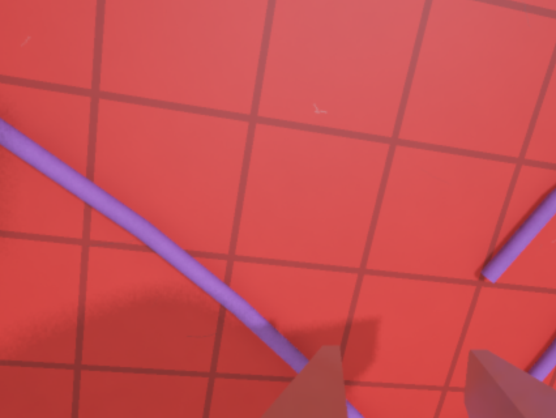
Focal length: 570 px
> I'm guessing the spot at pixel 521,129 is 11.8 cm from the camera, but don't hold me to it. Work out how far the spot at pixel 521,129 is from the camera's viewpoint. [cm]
roughly 18.9 cm
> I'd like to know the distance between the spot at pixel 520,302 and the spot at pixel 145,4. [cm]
roughly 16.3 cm
